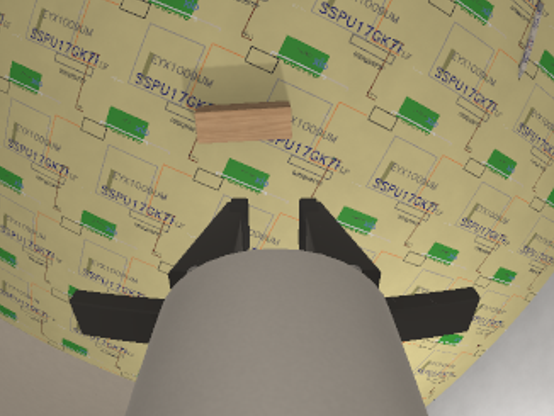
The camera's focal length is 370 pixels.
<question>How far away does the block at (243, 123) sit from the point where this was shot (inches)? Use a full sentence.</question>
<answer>The block at (243, 123) is at a depth of 15.3 in.</answer>
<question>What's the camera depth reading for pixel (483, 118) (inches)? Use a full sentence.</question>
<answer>The range from the camera to pixel (483, 118) is 16.8 in.</answer>
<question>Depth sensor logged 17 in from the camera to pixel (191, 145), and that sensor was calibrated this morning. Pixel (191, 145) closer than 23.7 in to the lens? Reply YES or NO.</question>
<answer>YES.</answer>
